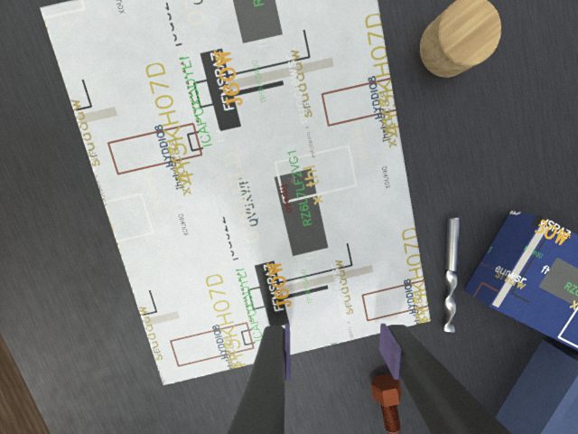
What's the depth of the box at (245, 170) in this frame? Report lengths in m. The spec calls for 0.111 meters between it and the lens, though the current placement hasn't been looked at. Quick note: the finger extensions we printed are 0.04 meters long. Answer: Approximately 0.1 meters
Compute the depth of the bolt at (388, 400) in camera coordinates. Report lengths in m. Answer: Approximately 0.184 meters
